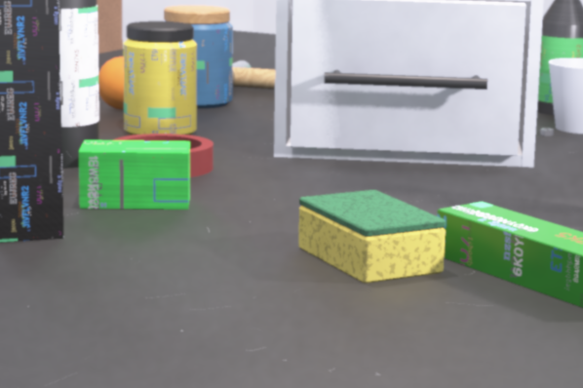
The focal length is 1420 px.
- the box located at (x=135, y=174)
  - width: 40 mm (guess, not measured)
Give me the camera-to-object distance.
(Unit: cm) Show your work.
Actual size ≈ 5.8 cm
Edge pixels: (134, 141), (134, 209)
Apparent size = 209 - 141 = 68 px
Distance from the camera = focal length * actual size / apparent size = 1420 * 5.8 / 68 = 121.1 cm
